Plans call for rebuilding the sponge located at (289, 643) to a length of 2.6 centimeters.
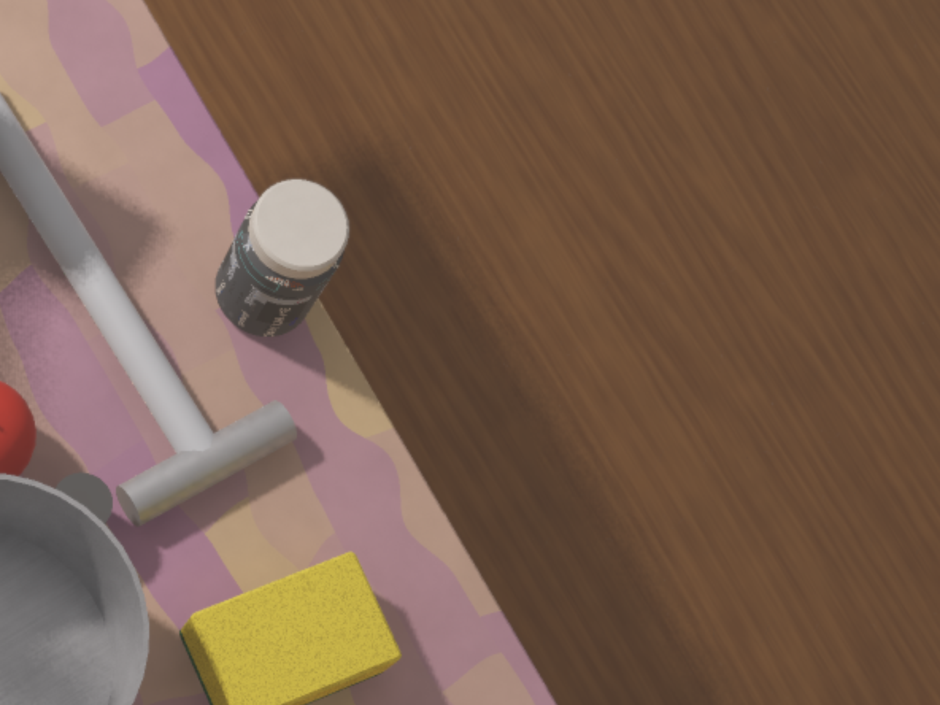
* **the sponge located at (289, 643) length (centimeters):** 11.1
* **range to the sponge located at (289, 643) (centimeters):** 119.1
